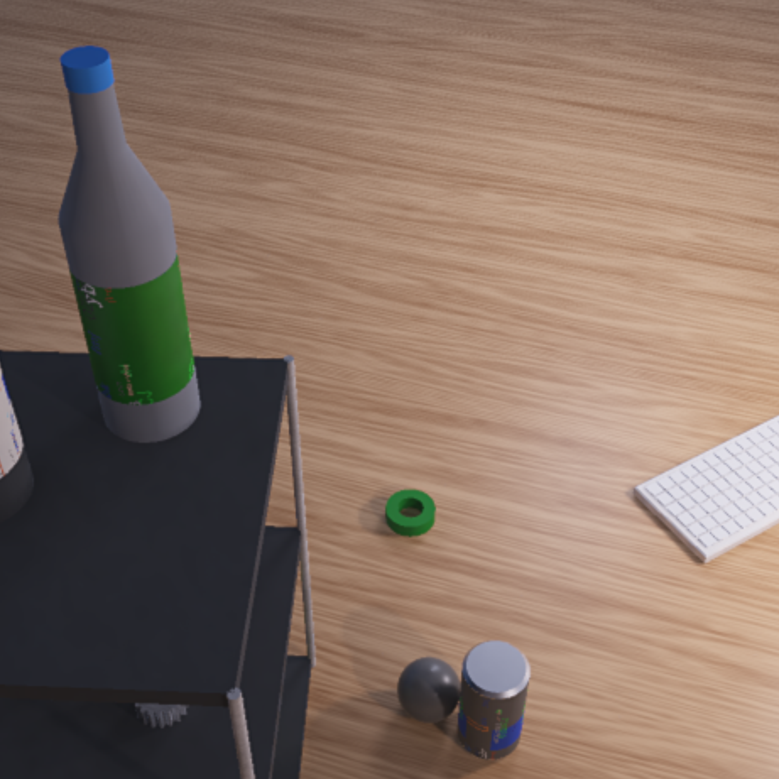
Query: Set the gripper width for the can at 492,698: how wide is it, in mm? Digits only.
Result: 62
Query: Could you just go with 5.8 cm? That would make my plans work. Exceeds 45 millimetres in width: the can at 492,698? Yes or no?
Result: Yes
